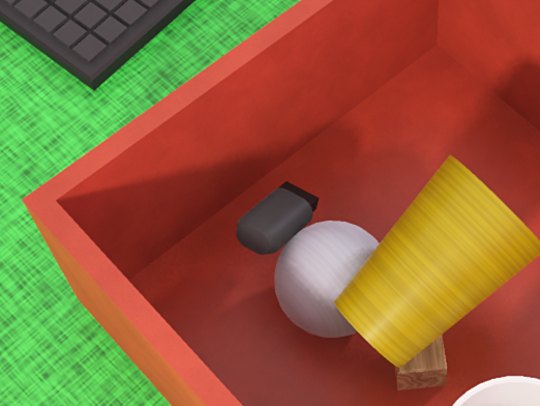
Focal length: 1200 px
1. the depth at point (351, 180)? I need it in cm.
75.5 cm.
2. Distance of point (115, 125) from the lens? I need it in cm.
79.6 cm.
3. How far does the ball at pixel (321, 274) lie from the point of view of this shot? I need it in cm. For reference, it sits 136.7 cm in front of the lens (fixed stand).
136.7 cm.
